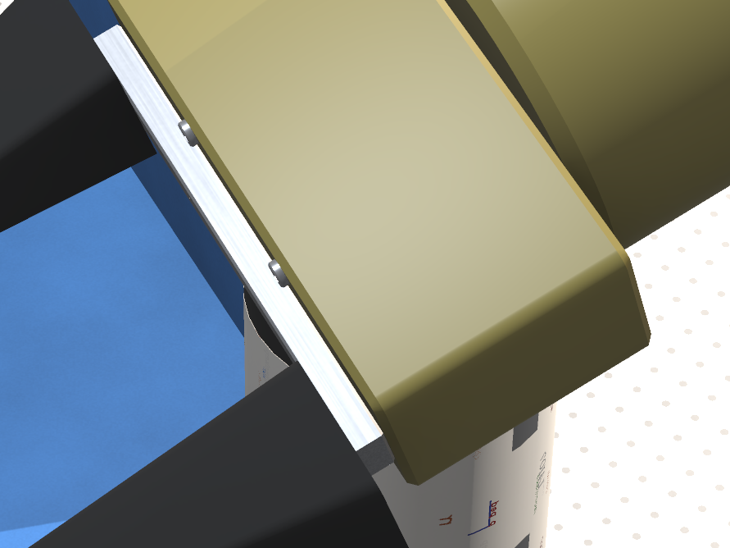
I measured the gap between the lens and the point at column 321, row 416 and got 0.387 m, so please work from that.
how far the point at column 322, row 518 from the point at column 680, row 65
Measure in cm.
7
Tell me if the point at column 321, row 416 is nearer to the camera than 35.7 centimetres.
Nope.
